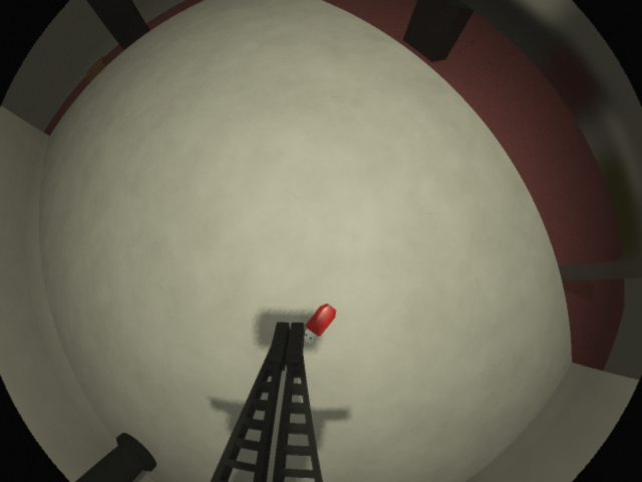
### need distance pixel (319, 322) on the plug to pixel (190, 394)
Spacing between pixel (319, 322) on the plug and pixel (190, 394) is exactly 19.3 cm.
19.3 cm

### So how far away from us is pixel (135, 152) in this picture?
21.9 cm

